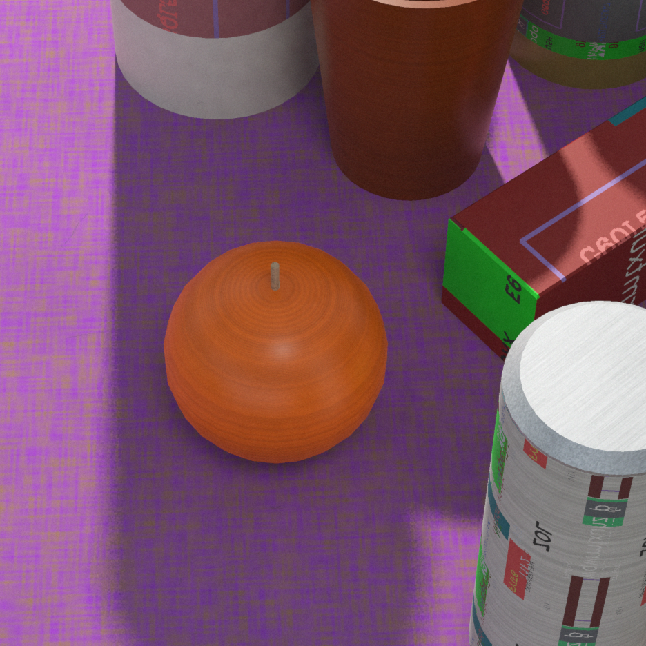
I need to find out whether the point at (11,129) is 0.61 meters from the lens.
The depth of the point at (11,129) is 0.749 meters.
